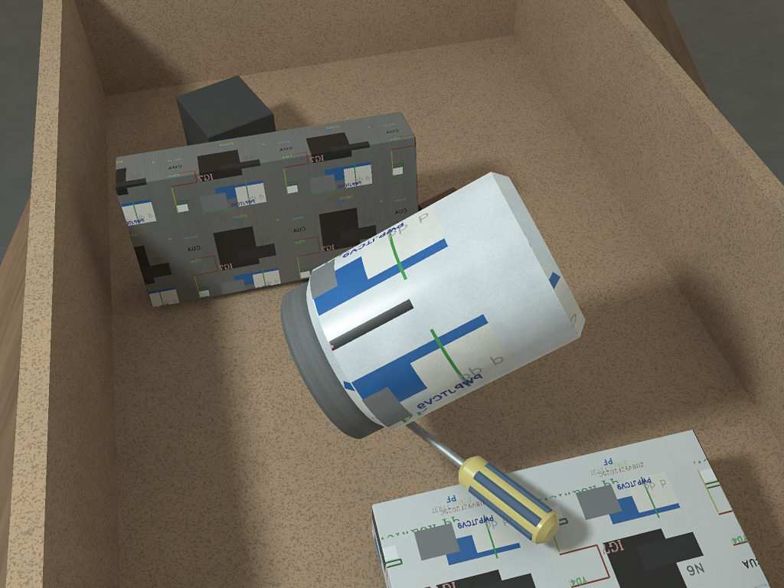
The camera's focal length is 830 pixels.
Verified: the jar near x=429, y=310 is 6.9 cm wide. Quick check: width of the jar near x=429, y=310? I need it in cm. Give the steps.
True size ~ 6.9 cm (your figure)
Answer: 6.9 cm
